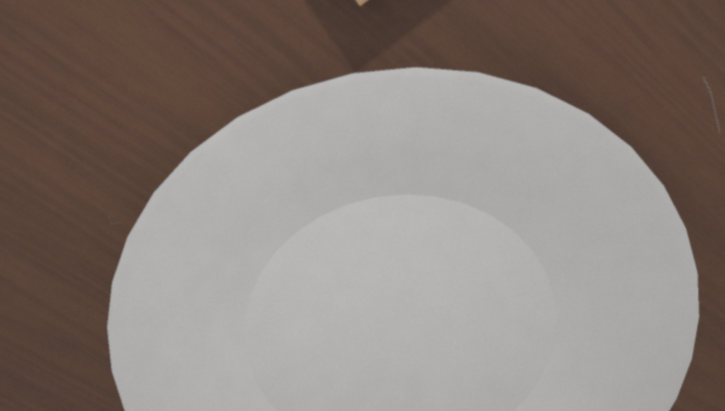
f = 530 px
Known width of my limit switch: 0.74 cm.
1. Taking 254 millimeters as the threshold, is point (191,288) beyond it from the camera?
nope
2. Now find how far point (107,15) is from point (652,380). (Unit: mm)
250
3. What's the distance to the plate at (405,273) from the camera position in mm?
211
